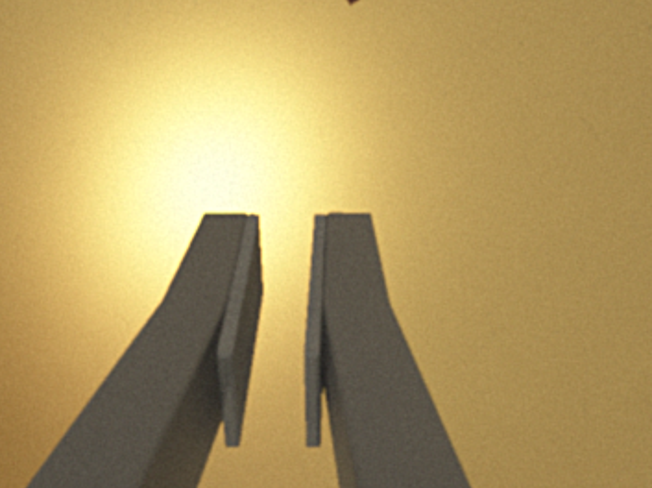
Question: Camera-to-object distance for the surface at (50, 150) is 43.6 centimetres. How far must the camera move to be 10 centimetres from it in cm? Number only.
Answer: 33.6

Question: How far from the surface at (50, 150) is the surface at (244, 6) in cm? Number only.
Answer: 14.2

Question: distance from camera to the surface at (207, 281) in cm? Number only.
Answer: 13.7

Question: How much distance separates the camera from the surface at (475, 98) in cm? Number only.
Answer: 40.7

